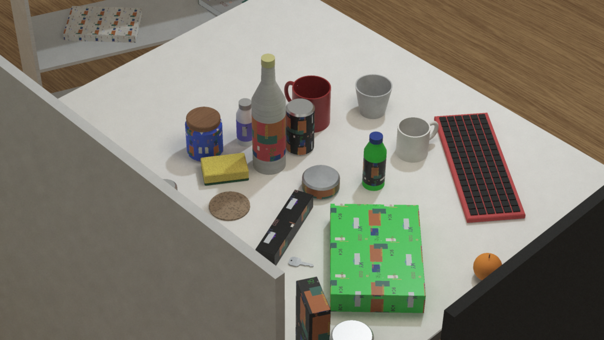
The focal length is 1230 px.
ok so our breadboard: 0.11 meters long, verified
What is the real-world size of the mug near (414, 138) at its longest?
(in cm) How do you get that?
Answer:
Distance from the camera ≈ 282.9 cm
Endpoints: (409, 162), (420, 117)
Span in pixels = sqrt((420 - 409)^2 + (162 - 117)^2) = 46 px
Physical span = distance from the camera * span in pixels / focal length = 282.9 * 46 / 1230 = 10.6 cm
